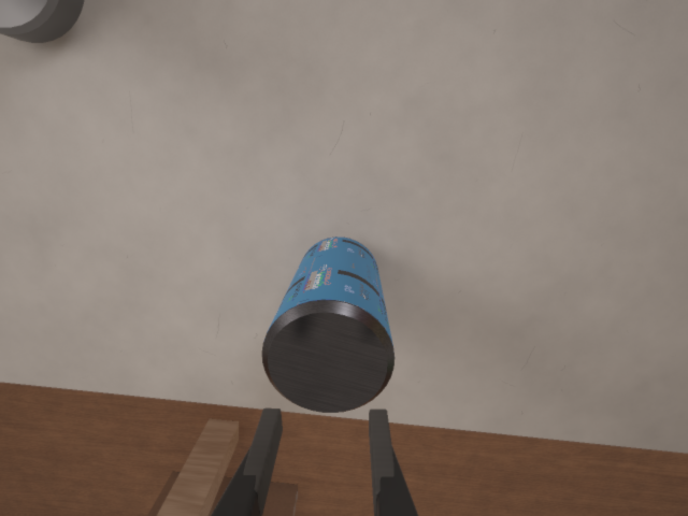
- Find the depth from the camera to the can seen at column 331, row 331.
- roughly 14.6 cm
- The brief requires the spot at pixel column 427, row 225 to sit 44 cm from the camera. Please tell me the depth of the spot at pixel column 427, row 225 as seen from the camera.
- roughly 25.2 cm
